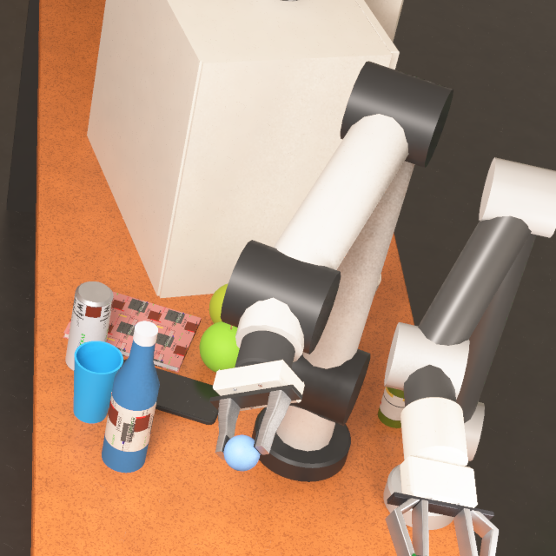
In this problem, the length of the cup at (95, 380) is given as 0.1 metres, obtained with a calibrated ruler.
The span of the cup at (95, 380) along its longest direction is 0.1 metres.
